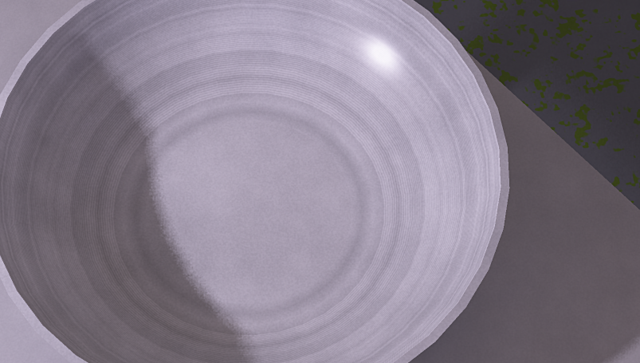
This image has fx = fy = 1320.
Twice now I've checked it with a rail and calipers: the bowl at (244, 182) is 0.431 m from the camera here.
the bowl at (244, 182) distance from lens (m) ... 0.431
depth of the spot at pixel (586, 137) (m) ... 0.962
